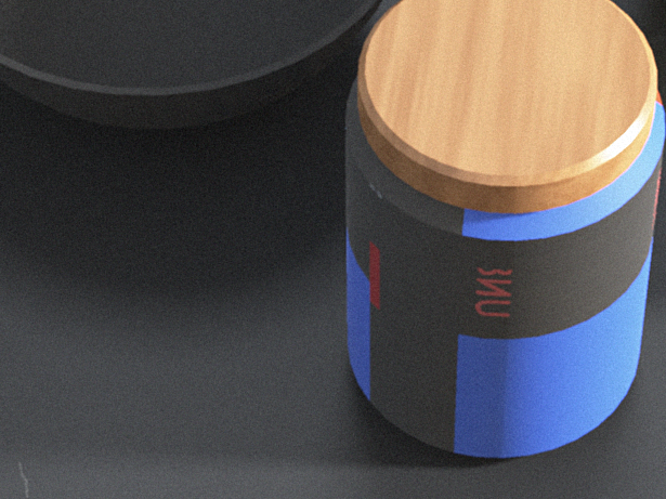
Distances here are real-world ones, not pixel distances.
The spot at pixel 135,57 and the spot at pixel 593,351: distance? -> 21.6cm.
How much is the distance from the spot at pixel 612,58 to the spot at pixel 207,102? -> 15.2cm.
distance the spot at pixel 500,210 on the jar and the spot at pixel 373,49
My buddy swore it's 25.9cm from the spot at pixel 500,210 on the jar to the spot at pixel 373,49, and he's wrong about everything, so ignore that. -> 6cm.
